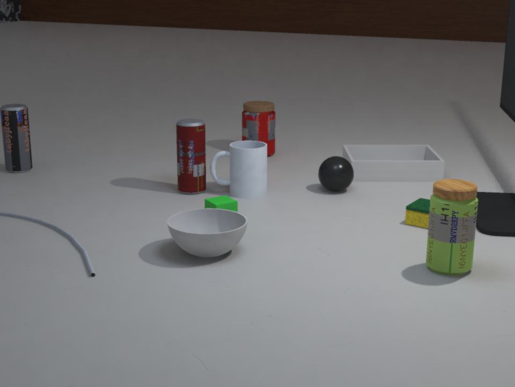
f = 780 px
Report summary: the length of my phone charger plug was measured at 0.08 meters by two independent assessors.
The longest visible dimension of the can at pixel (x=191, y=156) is 0.14 meters.
